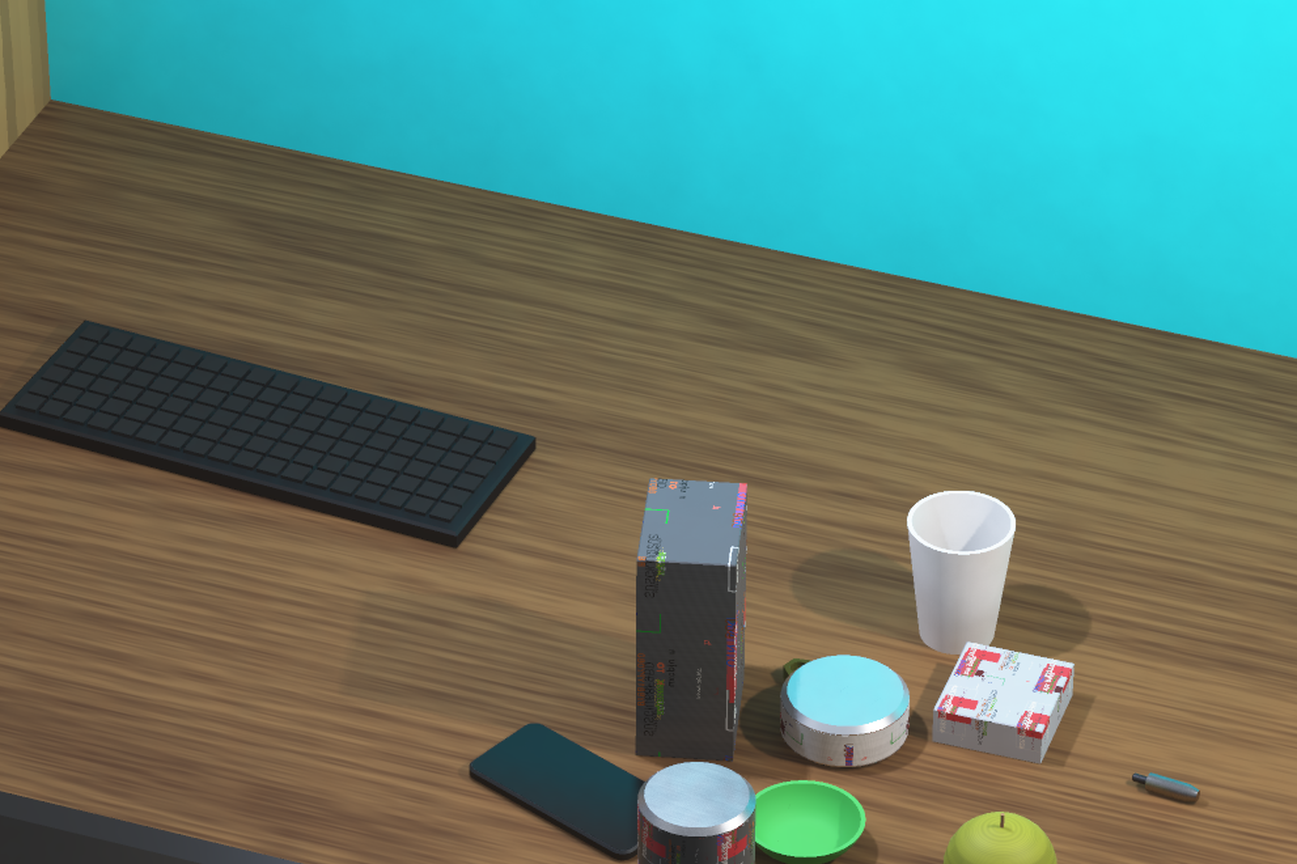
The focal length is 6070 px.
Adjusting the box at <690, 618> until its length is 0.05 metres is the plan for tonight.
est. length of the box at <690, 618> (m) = 0.18
